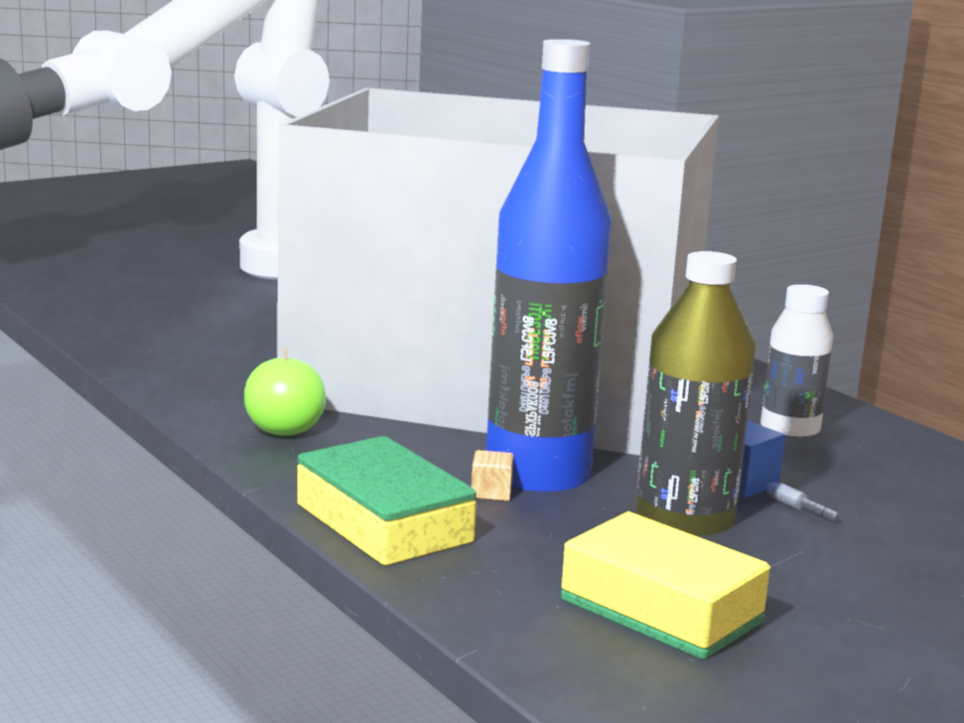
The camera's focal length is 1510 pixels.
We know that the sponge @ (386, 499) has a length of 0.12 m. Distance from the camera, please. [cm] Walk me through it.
True size = 12.0 cm (as stated)
Endpoints: (306, 453), (459, 545)
Size in pixels = √((459 − 306)² + (545 − 453)²) = 179 px
Depth = focal length × true size / size in pixels = 1510 × 12.0 / 179 = 101.2 cm
